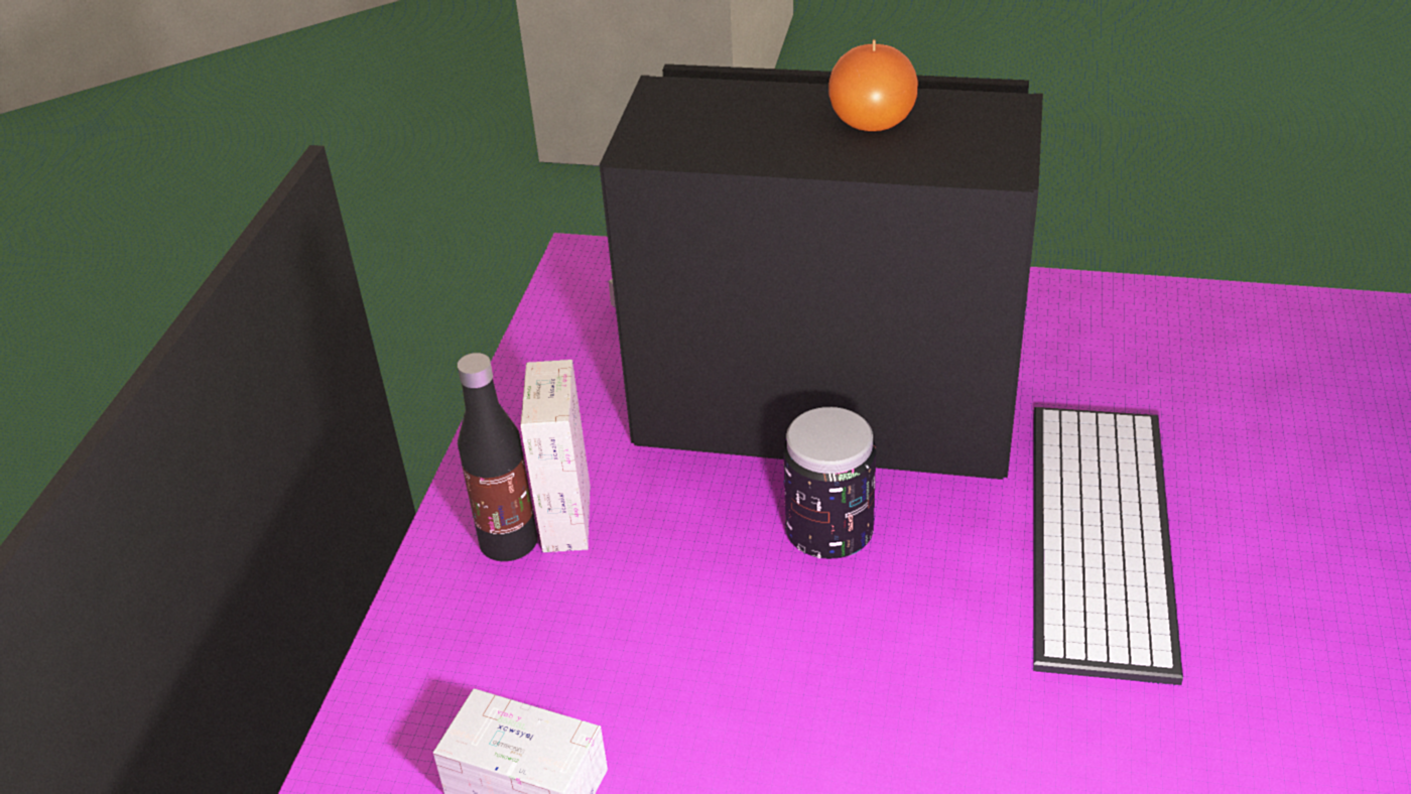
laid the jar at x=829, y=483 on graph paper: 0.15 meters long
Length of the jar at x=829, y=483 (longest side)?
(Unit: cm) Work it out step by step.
Actual span: about 15.0 cm (from the question)
Answer: 15.0 cm
